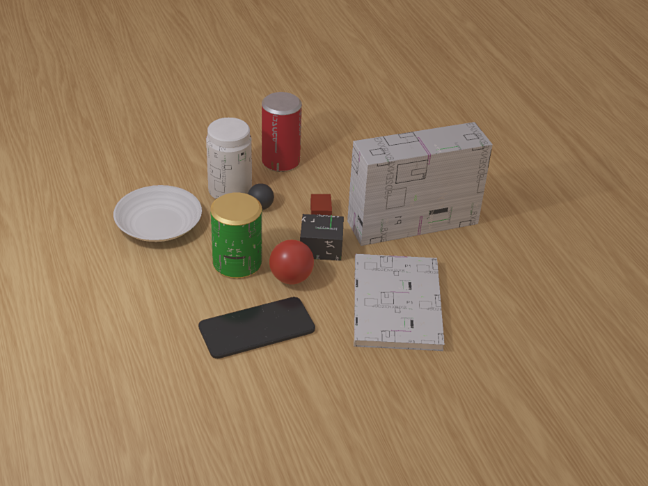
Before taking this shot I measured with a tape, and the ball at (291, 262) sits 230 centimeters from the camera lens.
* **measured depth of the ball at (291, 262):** 230 centimeters
